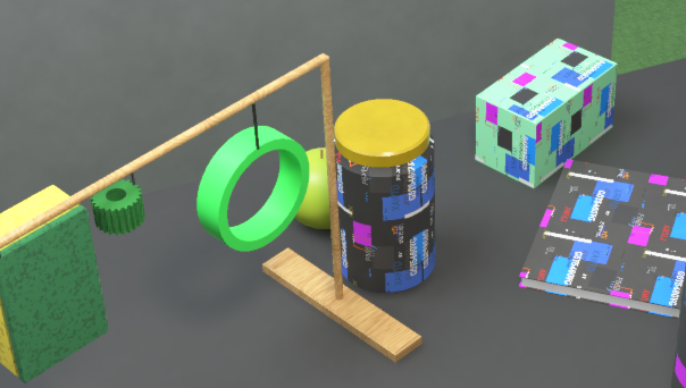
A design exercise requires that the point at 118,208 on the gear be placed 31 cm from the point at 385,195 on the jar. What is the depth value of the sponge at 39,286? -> 106.2 cm
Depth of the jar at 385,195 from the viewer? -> 126.5 cm
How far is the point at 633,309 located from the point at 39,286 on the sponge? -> 50.6 cm
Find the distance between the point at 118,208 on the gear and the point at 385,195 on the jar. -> 27.2 cm
